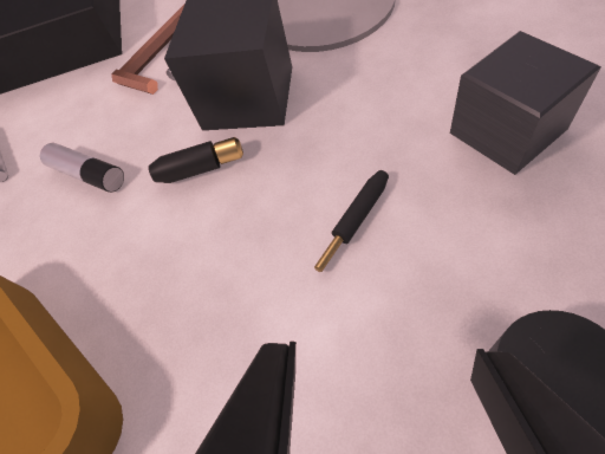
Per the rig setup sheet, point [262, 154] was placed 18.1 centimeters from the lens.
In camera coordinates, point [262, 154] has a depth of 18.1 centimeters.
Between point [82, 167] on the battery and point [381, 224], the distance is 13.1 centimeters.
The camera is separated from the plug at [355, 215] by 14.9 centimeters.
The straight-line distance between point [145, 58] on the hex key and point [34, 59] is 6.3 centimeters.
